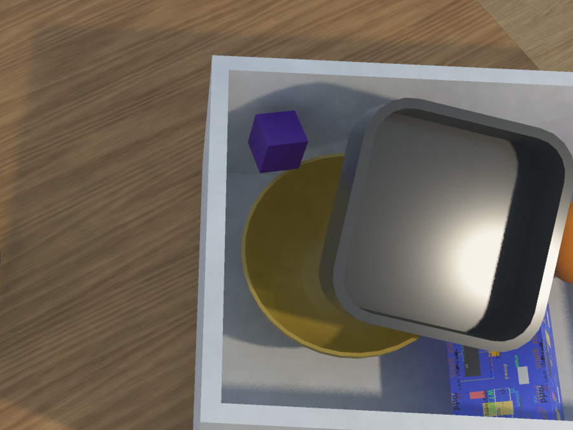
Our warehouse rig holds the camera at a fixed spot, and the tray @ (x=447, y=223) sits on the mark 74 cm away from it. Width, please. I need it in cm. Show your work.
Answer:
Depth = 74.0 cm (given)
Endpoints: (334, 197), (559, 249)
Size in the image = √((559 - 334)² + (249 - 197)²) = 231 px
Focal length ≈ 990 px
Actual size = depth · size in the image / focal length = 74.0 · 231 / 990 = 17.3 cm
